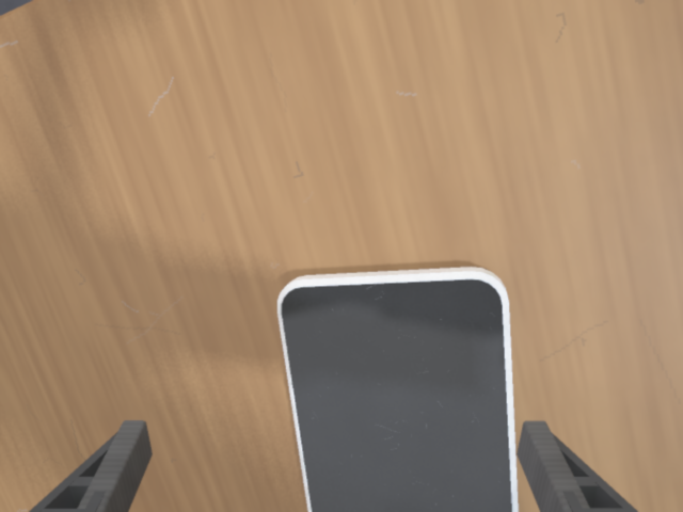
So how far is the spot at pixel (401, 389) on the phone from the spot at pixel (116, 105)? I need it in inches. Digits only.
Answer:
5.4
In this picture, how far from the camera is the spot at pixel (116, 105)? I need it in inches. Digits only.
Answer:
7
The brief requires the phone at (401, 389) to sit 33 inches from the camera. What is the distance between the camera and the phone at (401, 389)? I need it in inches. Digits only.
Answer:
6.8
